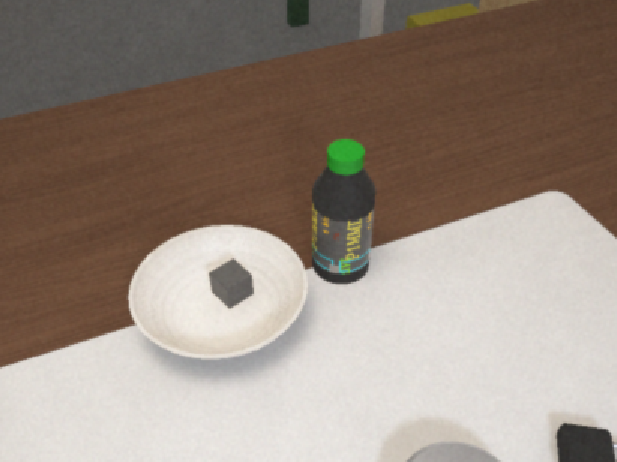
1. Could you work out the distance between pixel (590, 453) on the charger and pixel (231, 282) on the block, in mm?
about 308 millimeters
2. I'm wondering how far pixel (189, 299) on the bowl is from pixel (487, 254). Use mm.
about 286 millimeters
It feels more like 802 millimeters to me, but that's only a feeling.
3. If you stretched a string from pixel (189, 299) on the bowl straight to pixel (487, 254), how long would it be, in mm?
about 286 millimeters
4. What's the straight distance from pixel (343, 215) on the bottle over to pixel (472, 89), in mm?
about 396 millimeters
